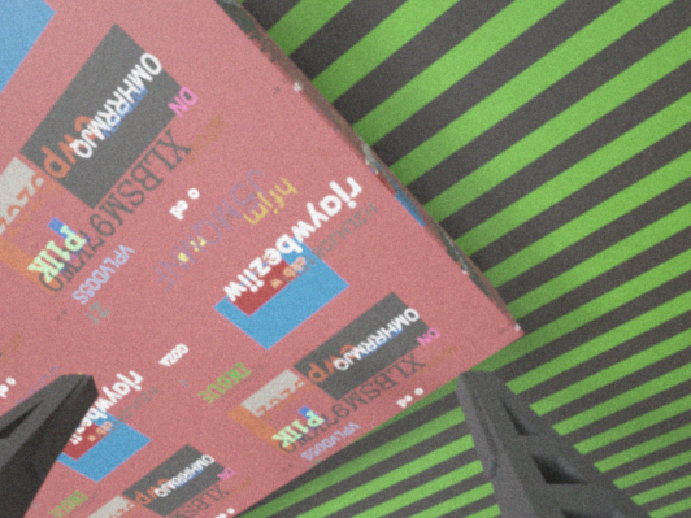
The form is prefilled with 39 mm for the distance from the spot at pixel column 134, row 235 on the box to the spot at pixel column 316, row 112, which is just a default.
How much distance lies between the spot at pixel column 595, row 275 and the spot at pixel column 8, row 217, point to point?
167 mm
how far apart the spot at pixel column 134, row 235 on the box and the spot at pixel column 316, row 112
52 mm
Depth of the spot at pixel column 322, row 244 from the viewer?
98 mm
